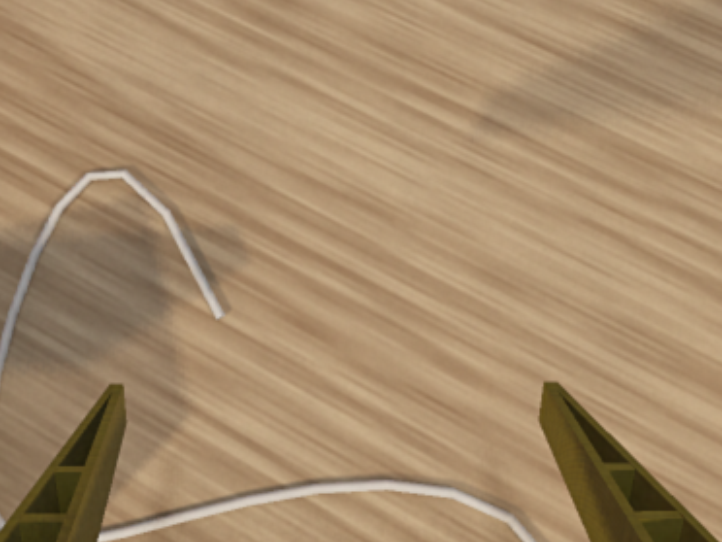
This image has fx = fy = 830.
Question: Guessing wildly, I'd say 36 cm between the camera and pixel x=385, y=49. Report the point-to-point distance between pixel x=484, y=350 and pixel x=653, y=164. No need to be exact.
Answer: 8 cm

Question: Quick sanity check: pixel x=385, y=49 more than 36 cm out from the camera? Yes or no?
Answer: no

